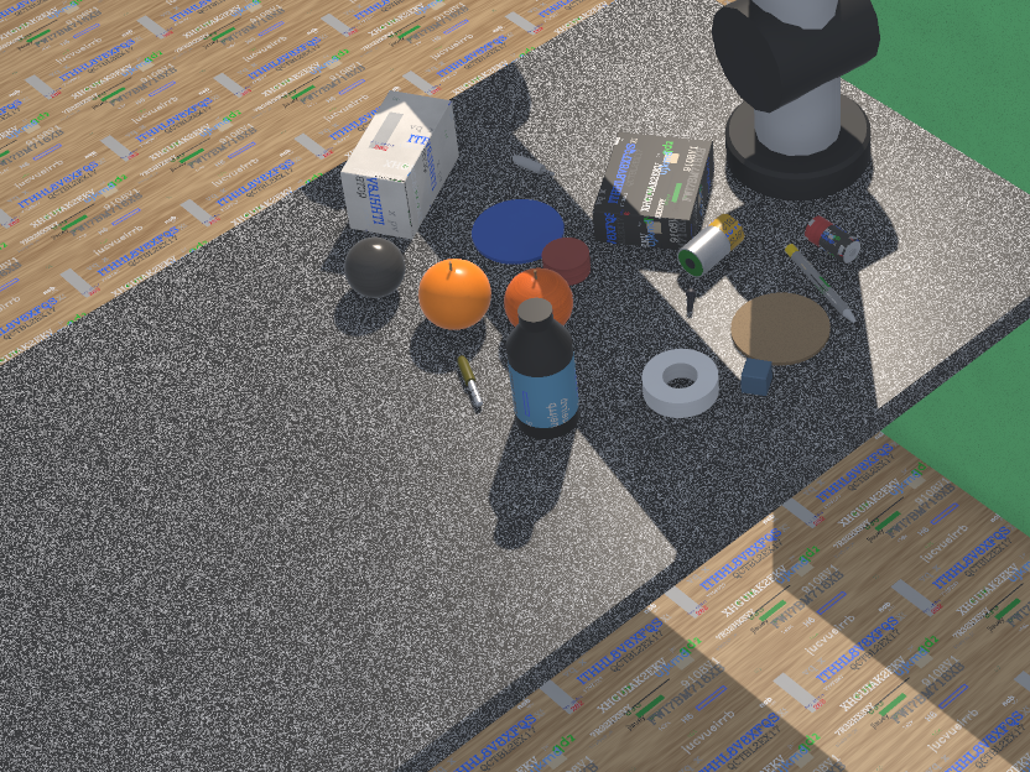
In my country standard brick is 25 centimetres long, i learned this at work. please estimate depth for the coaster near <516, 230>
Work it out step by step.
Actual size ≈ 8.8 cm
Opposite edges: (472, 231), (563, 231)
Size in pixels = 563 - 472 = 91 px
Focal length ≈ 2630 px
Depth = focal length × actual size / size in pixels = 2630 × 8.8 / 91 = 254.3 cm
